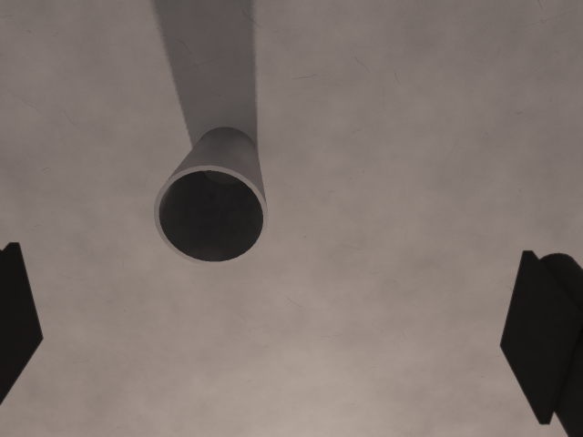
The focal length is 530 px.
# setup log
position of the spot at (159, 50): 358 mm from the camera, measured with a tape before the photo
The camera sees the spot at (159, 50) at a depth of 358 mm.
